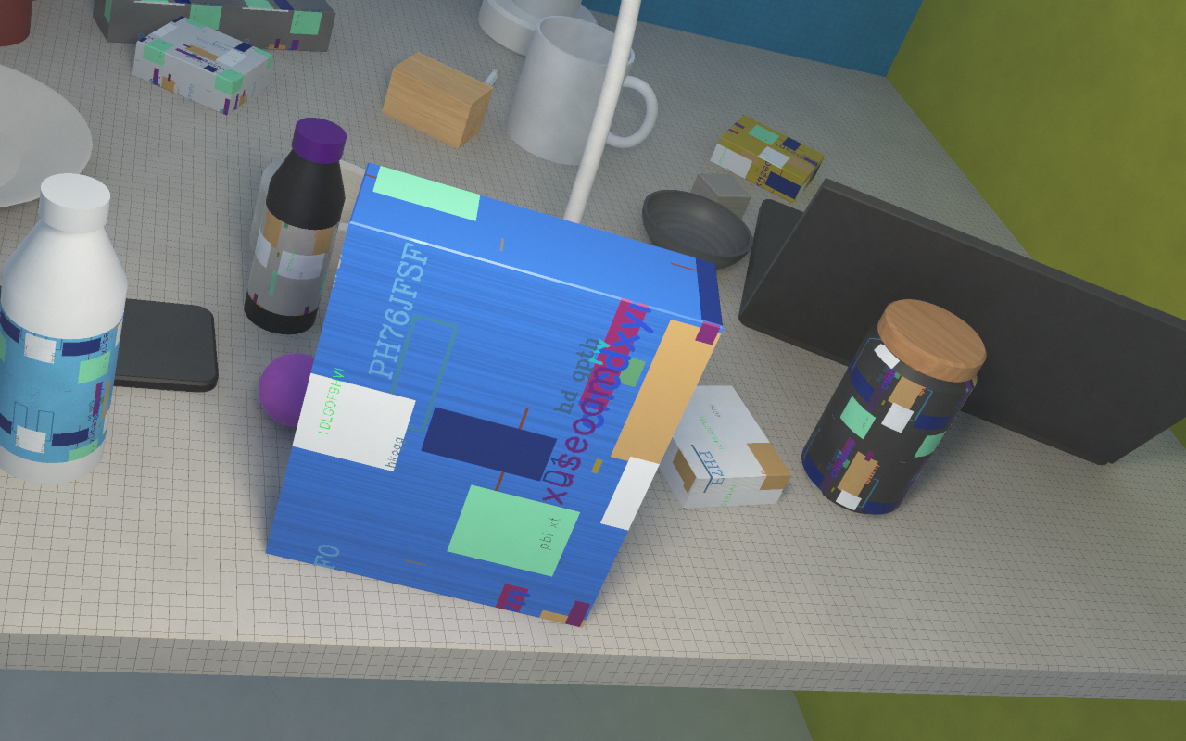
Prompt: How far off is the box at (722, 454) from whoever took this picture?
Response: 84 centimetres

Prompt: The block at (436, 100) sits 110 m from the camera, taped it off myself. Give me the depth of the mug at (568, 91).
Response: 110 centimetres

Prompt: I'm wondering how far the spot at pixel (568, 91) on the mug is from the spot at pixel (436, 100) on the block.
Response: 10.9 centimetres

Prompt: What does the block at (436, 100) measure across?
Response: 8.1 centimetres

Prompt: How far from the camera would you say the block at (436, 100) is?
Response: It looks closer to 108.6 centimetres, so I'd double-check that 110 m.

